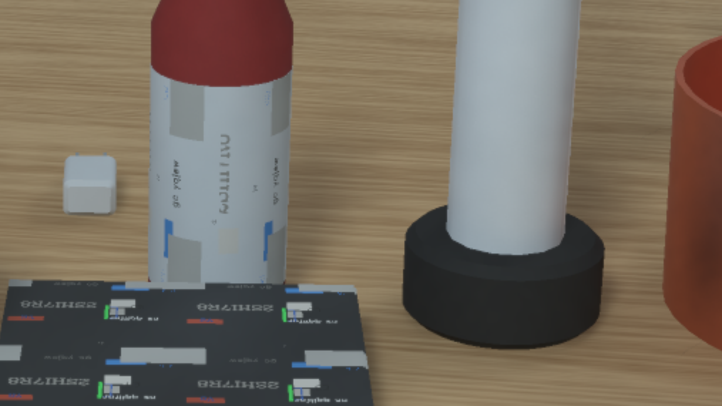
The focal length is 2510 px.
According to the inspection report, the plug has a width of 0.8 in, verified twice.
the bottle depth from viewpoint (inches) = 34
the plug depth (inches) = 39.1
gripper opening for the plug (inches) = 0.8
